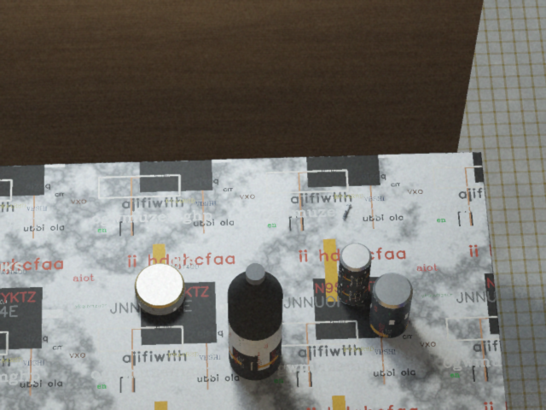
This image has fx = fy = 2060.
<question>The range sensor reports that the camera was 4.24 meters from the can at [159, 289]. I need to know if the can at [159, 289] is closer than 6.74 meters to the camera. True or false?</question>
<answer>True</answer>
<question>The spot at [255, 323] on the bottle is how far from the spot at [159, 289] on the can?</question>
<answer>0.35 meters</answer>
